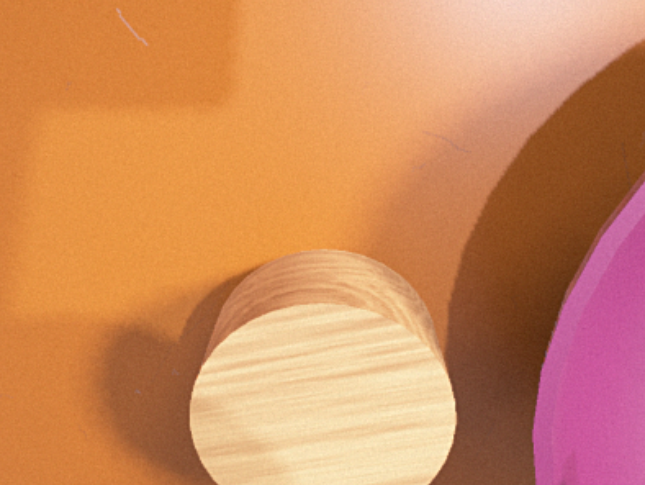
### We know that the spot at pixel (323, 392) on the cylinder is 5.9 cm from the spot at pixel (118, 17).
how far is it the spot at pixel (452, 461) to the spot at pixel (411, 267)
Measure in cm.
Straight line: 3.9 cm.

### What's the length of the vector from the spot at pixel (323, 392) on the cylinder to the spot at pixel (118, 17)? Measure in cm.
You said it's 5.9 cm.

